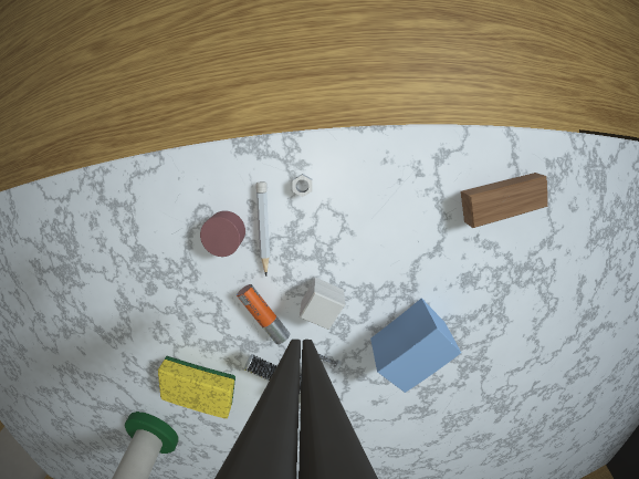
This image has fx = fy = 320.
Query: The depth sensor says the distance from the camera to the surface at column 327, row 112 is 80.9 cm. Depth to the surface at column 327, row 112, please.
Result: The surface at column 327, row 112 sits 80.9 cm from the camera.
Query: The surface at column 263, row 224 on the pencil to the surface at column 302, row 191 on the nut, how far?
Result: Taking depth into account, the surface at column 263, row 224 on the pencil and the surface at column 302, row 191 on the nut are 4.3 cm apart.
